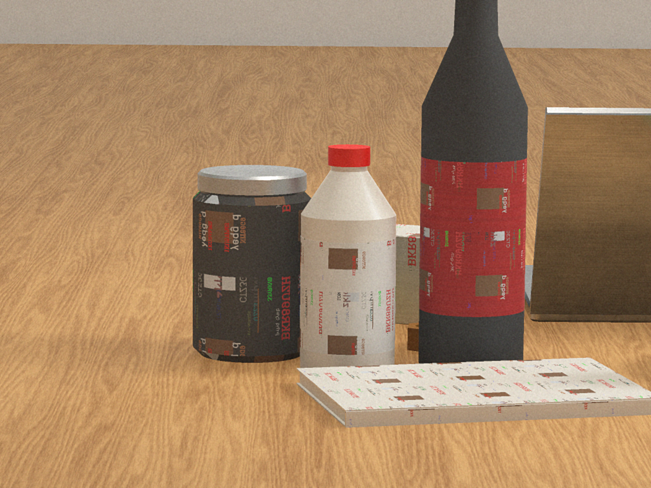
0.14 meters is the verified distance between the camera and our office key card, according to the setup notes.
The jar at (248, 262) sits 1.92 meters from the camera.
